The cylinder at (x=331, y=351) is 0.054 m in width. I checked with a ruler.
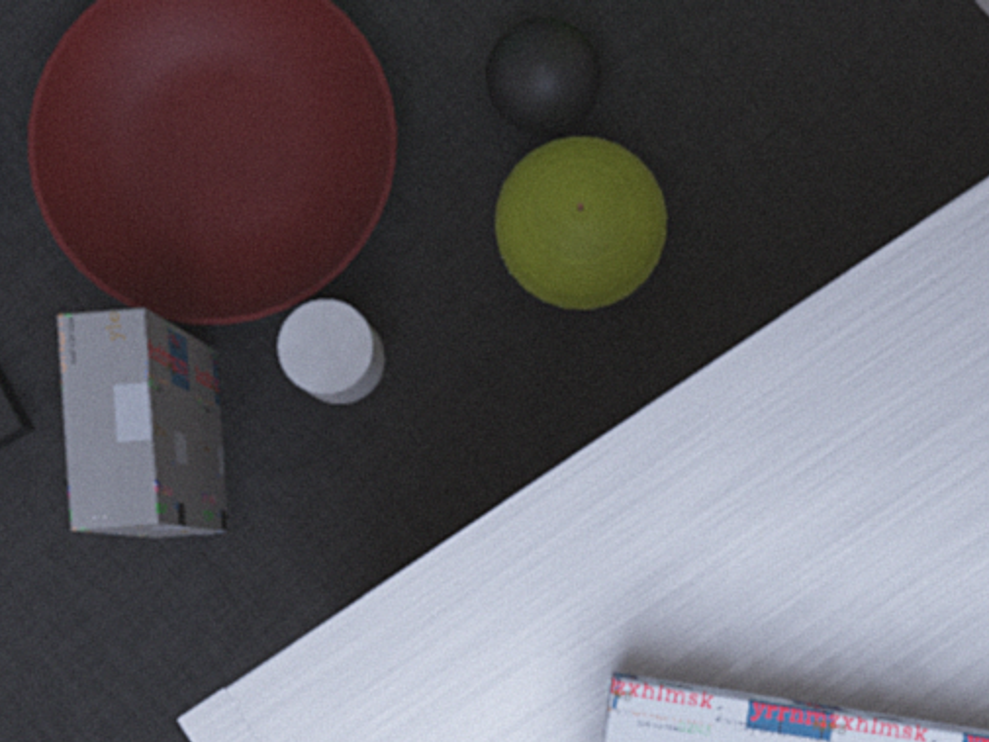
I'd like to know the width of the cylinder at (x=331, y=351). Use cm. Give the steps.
Real span = 5.4 cm (your figure)
Answer: 5.4 cm
